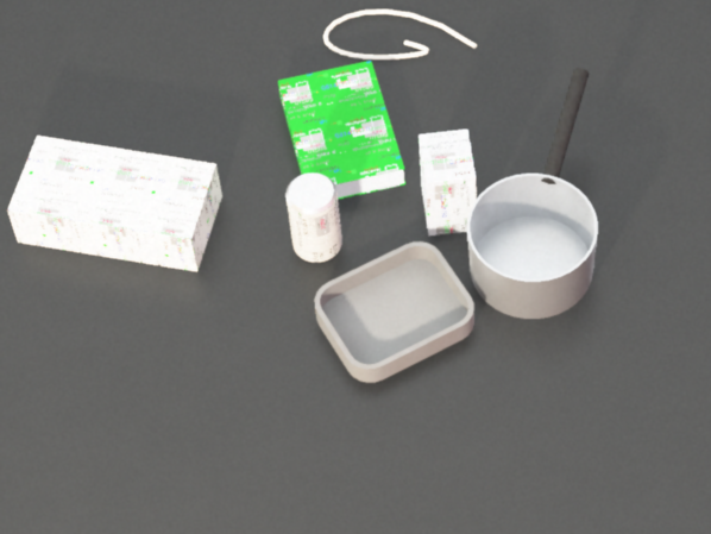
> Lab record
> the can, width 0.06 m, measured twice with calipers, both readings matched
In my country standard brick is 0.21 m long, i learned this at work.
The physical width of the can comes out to 0.06 m.
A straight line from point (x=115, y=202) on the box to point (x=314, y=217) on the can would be 0.27 m long.
